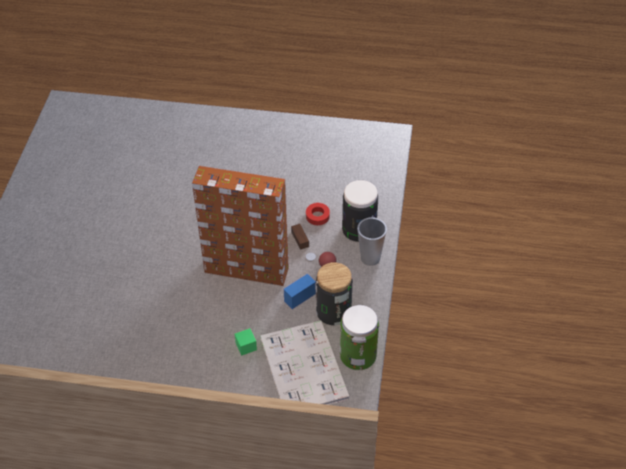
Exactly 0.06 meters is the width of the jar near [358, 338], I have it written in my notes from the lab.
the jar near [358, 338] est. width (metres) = 0.06
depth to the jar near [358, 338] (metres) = 1.66
